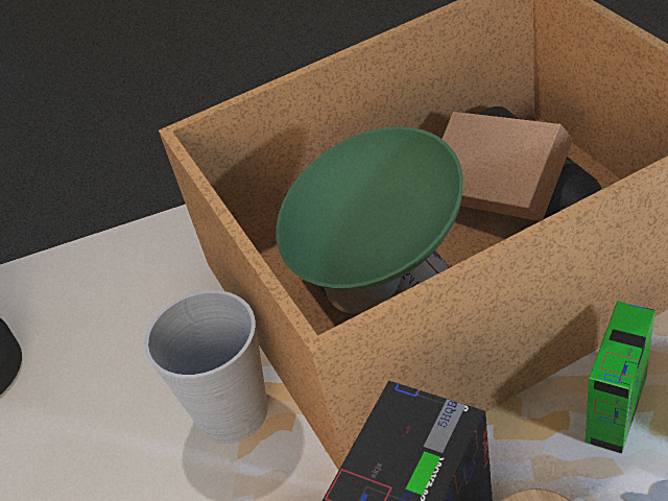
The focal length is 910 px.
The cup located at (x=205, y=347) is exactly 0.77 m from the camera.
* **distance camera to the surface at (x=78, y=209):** 2.323 m
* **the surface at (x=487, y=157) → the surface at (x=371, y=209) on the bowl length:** 0.155 m
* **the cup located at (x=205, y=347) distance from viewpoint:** 0.77 m
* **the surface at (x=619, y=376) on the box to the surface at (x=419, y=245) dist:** 0.177 m
